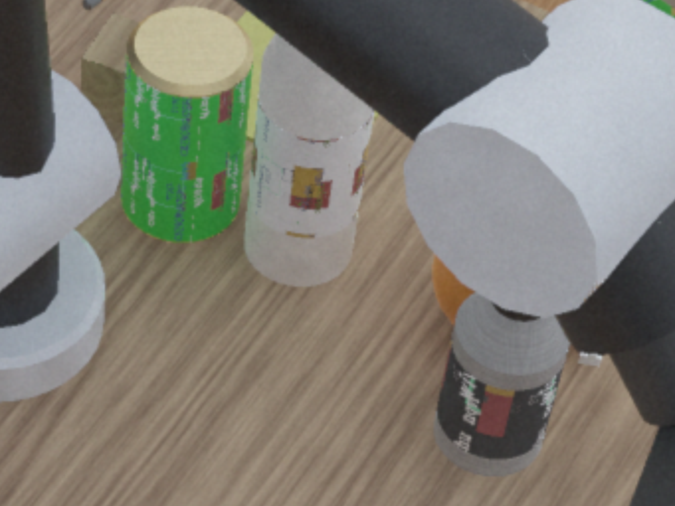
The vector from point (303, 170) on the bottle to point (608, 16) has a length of 0.359 metres.
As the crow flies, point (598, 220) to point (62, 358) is 0.439 metres.
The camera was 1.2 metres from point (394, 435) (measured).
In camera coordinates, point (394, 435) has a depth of 1.2 metres.
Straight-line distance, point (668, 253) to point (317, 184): 0.366 metres.
